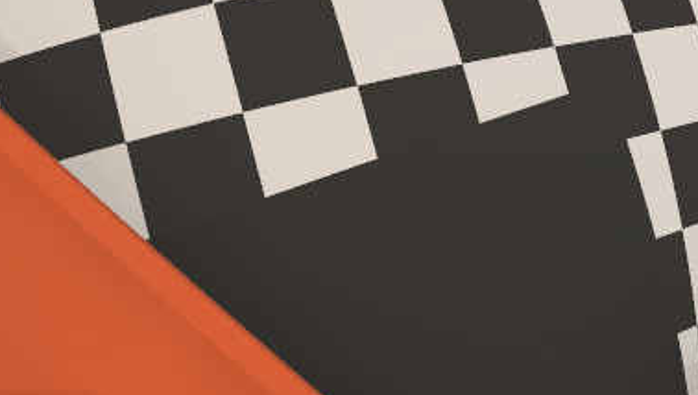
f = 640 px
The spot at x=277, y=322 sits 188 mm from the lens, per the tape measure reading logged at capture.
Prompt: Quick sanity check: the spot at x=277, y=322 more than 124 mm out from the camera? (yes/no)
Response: yes

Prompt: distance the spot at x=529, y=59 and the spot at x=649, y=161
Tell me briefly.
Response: From the spot at x=529, y=59 to the spot at x=649, y=161 it is 58 mm.

